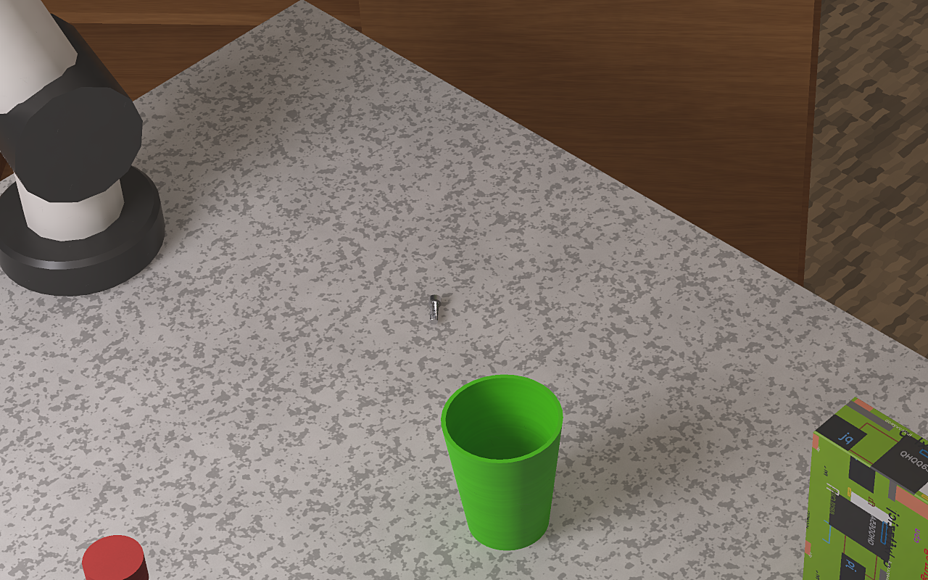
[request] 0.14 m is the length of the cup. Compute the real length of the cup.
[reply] 0.14 m.
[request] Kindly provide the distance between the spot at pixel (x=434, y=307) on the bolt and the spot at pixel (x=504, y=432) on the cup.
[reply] 0.22 m.
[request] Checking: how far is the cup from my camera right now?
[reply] 1.83 m.
